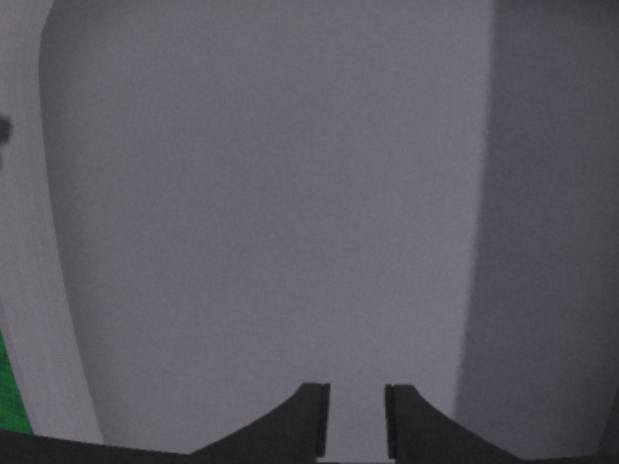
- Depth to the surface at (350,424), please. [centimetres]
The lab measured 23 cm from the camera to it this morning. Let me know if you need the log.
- 23 cm
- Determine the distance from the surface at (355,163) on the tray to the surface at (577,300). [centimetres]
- Around 11.2 cm
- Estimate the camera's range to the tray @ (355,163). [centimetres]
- Around 19.3 cm
